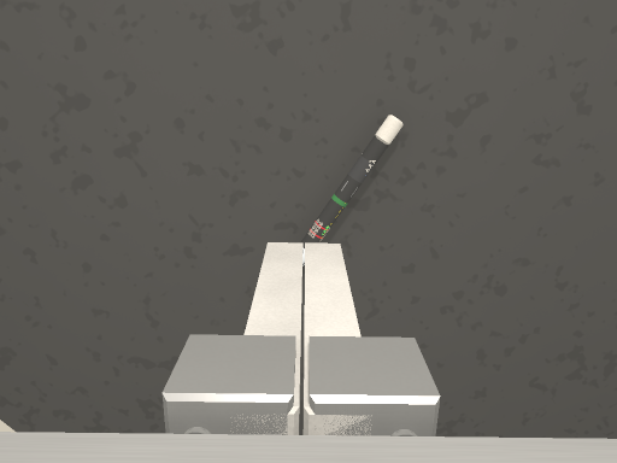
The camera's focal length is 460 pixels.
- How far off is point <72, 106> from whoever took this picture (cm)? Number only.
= 20.5
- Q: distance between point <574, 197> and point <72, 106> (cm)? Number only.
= 24
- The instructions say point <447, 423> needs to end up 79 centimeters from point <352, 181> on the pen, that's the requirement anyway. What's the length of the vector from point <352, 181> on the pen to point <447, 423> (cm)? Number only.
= 16.1
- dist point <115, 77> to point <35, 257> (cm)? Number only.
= 9.9
